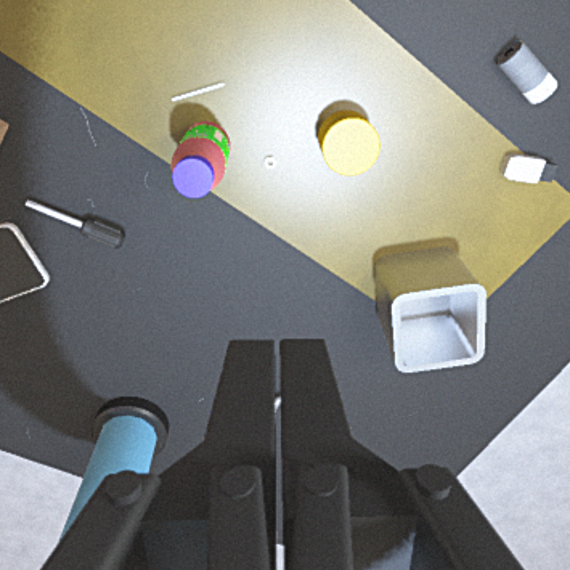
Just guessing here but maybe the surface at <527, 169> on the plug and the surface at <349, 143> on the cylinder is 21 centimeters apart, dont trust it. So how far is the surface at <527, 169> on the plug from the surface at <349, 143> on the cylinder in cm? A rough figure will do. 18
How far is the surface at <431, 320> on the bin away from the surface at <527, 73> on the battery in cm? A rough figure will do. 26
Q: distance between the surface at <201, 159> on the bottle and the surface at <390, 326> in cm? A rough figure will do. 24
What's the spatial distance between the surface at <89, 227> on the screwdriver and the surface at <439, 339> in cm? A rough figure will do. 37
